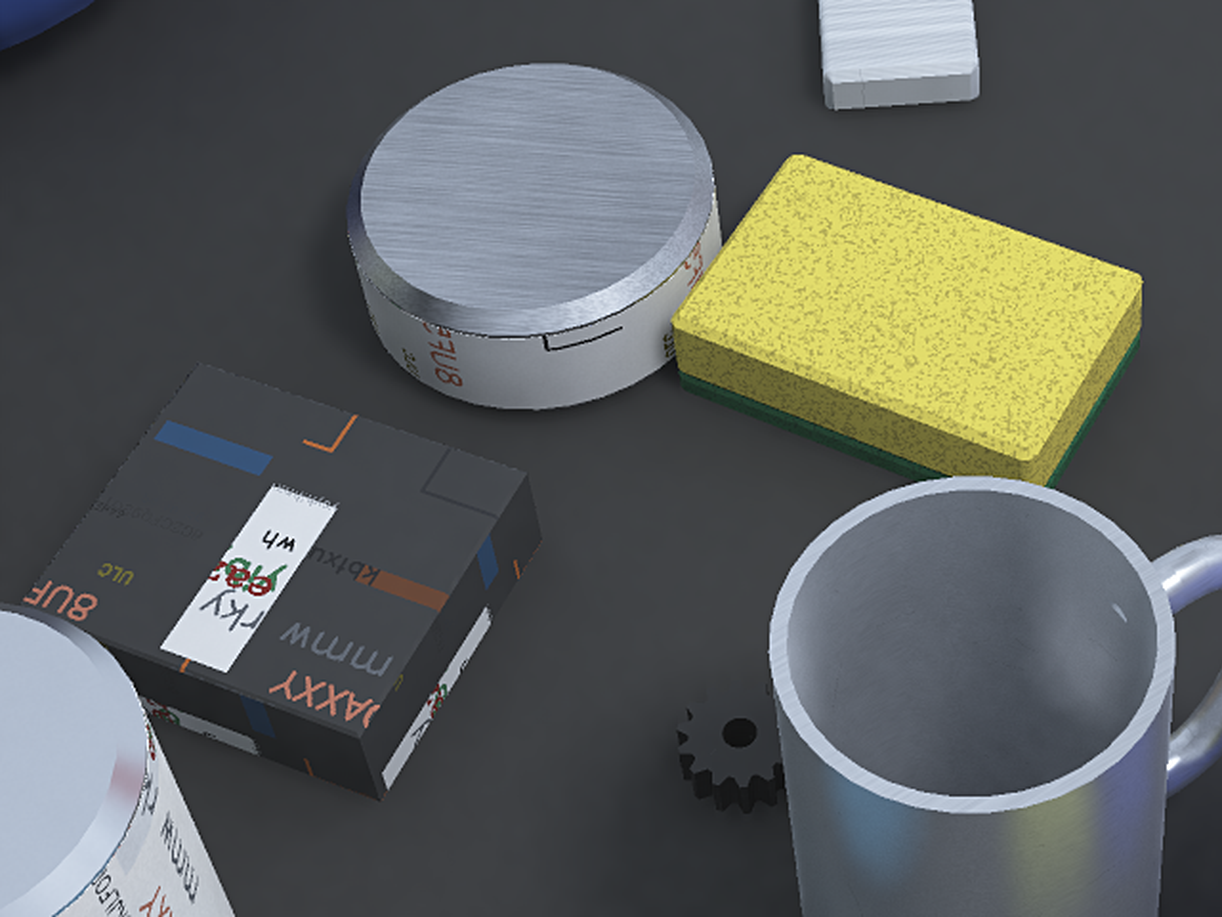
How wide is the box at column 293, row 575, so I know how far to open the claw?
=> ~88 mm.
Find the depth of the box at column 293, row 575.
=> ~618 mm.
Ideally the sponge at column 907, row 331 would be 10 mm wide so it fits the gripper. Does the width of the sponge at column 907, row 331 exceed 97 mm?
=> Nope.
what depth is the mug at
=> ~569 mm.
